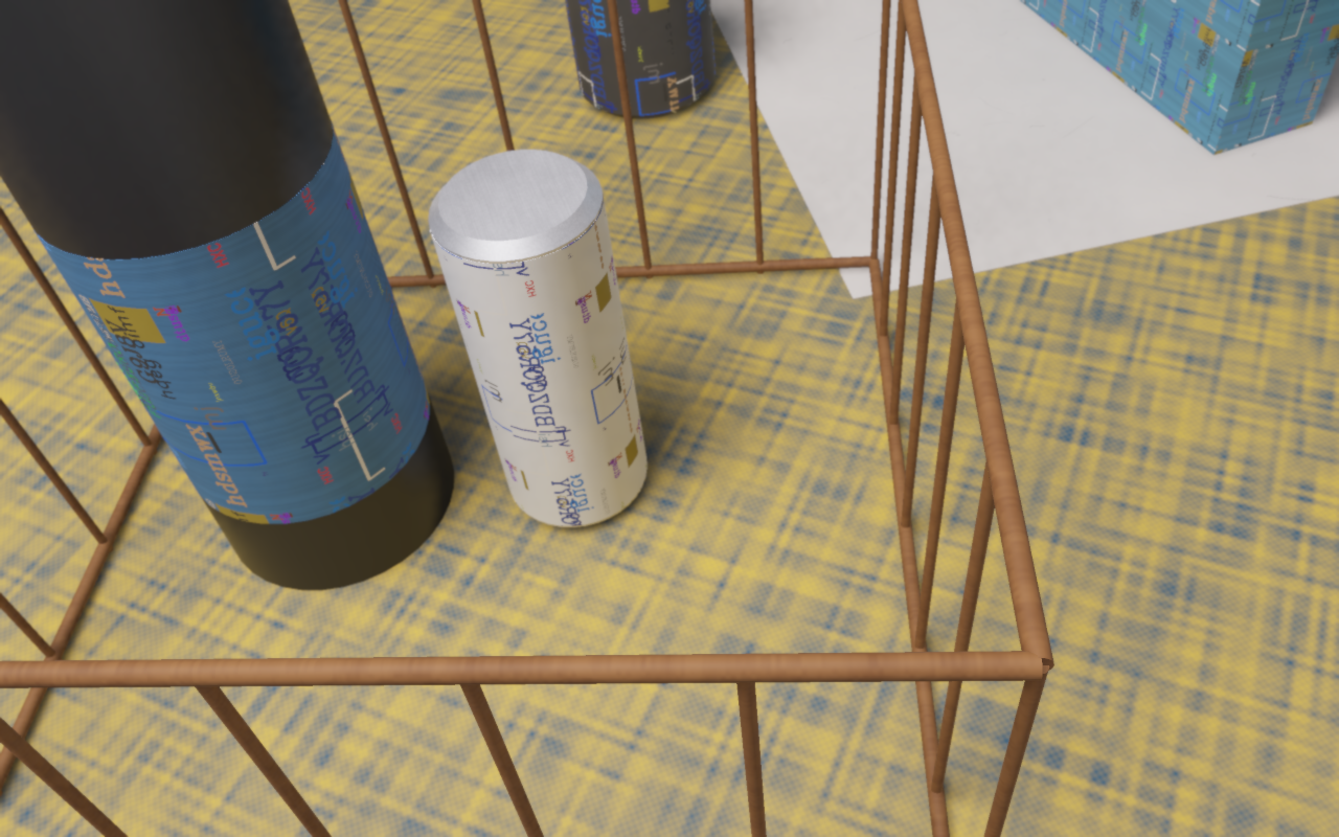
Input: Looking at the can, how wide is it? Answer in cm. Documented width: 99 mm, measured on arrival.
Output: 9.9 centimeters, going by the figure you gave.
